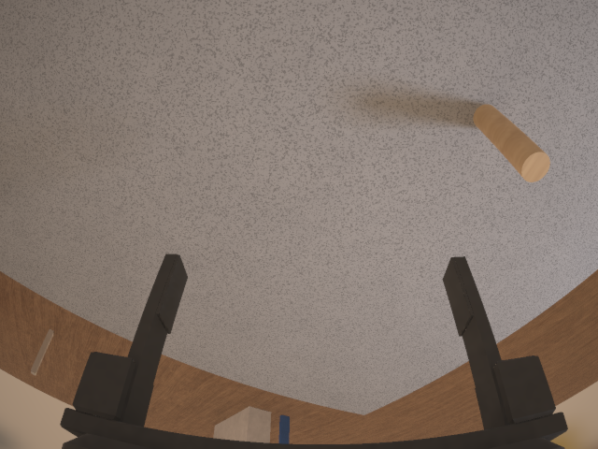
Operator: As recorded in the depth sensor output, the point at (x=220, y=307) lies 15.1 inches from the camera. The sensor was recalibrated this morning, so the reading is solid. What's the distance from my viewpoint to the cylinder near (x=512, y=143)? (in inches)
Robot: 7.3 inches
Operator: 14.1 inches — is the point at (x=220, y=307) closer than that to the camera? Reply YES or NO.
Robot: NO
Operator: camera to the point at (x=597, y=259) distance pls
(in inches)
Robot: 13 inches
